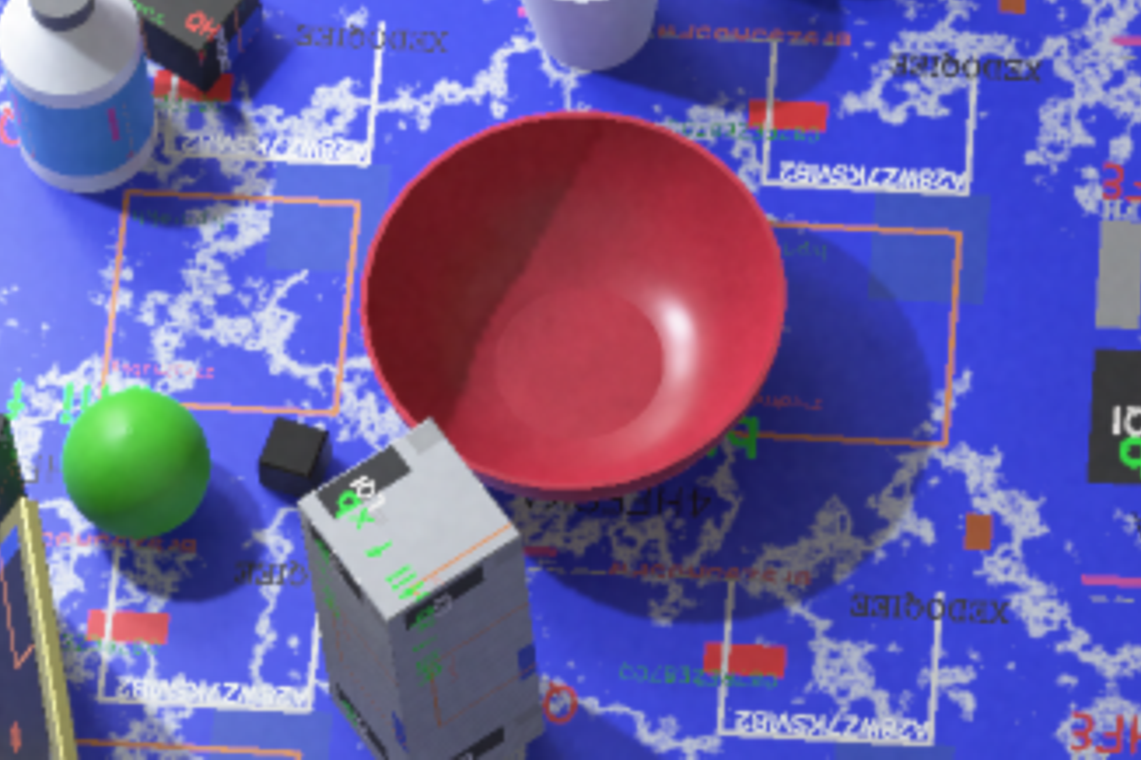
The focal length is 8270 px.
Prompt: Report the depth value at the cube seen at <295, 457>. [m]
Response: It's 3.7 m away.

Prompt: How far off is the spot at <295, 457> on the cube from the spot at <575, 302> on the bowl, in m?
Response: It's about 0.15 m.

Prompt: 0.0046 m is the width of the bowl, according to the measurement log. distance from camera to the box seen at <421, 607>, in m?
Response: Somewhere near 3.47 m.

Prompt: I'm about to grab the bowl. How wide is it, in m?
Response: Roughly 0.19 m. The 0.0046 m figure must have the wrong number or unit.

